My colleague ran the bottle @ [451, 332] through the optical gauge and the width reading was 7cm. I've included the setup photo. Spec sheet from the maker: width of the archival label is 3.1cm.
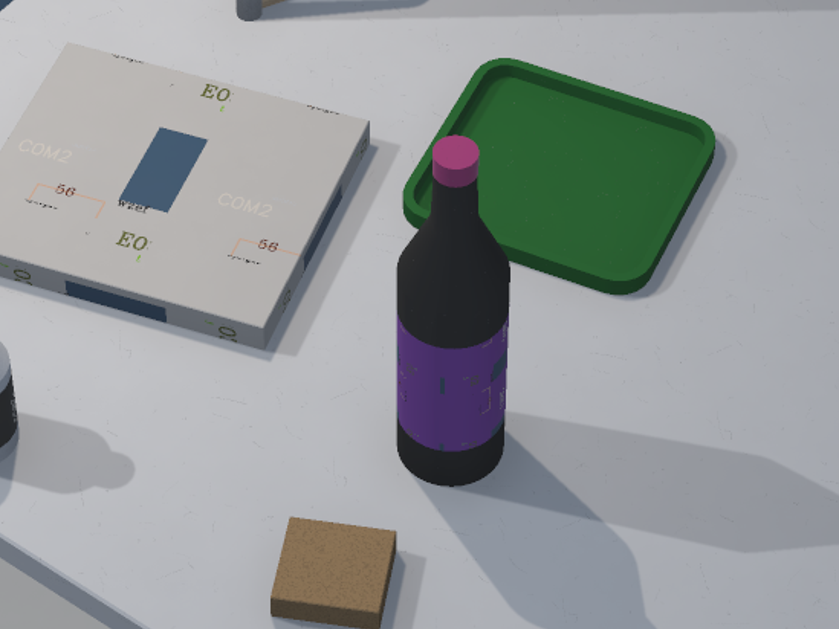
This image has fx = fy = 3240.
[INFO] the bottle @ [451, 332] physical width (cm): 7
